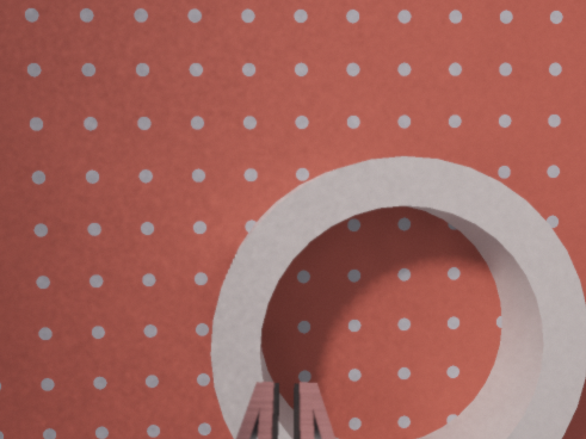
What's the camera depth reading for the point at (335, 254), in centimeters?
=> 16 cm
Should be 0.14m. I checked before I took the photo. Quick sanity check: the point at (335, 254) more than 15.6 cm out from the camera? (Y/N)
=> N
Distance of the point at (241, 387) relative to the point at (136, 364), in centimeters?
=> 3.5 cm
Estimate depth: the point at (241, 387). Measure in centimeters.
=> 11.9 cm
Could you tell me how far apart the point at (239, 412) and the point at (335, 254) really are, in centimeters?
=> 4.7 cm
